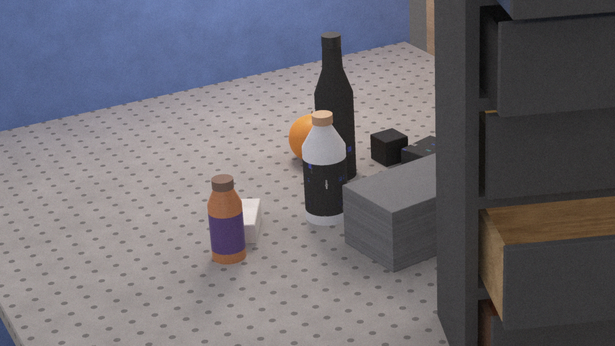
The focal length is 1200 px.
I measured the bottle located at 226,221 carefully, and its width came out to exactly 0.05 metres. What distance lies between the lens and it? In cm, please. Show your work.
Actual span ≈ 5.0 cm, as given
Edge pixels: (208, 220), (243, 217)
Span in the image = √((243 − 208)² + (220 − 217)²) = 35 px
Depth = focal length × actual span / span in the image = 1200 × 5.0 / 35 = 171.4 cm
